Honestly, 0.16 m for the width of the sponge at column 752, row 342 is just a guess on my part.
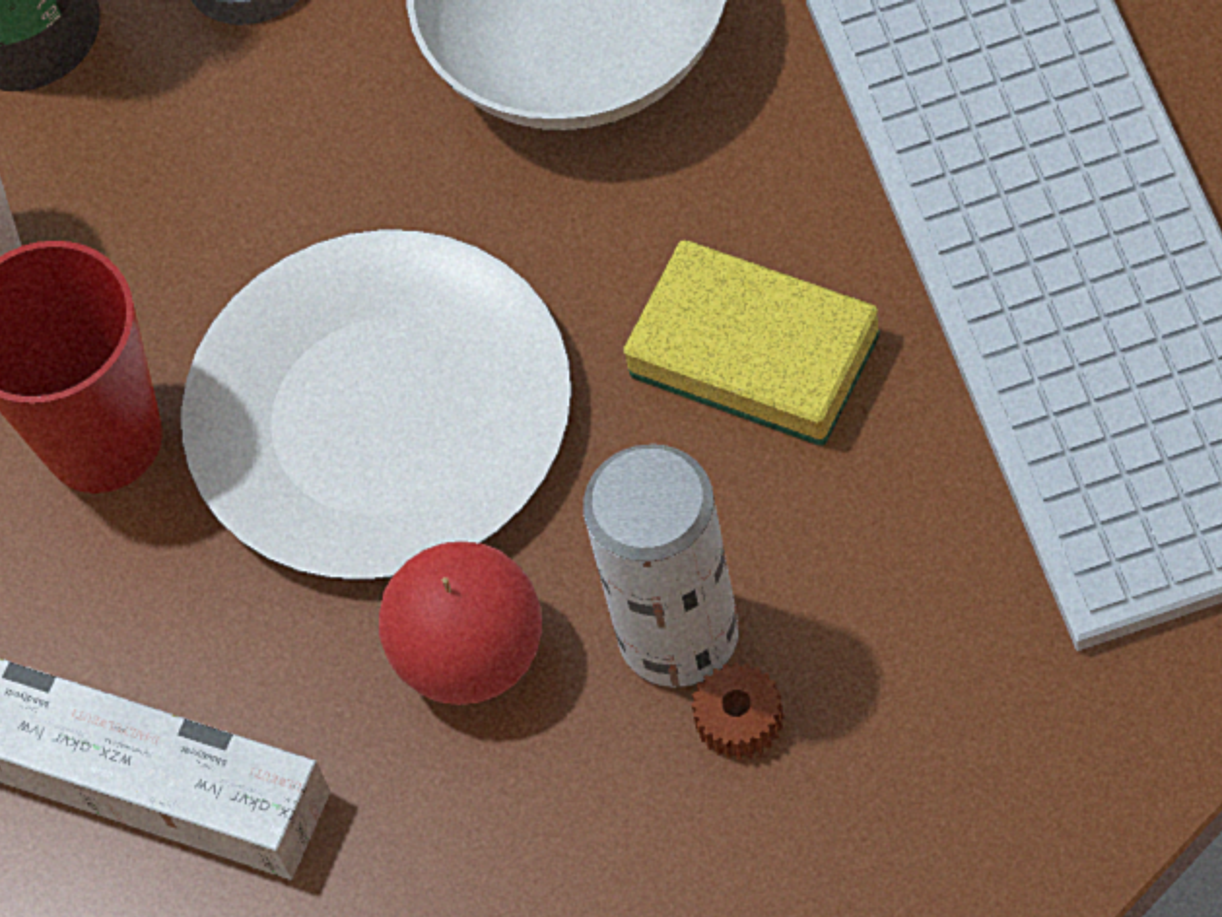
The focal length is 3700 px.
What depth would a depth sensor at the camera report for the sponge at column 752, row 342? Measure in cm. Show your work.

True size ≈ 6.8 cm
Endpoints: (727, 410), (777, 272)
Size in the image = √((777 − 727)² + (410 − 272)²) = 147 px
Depth = focal length × true size ÷ size in the image = 3700 × 6.8 ÷ 147 = 171.2 cm
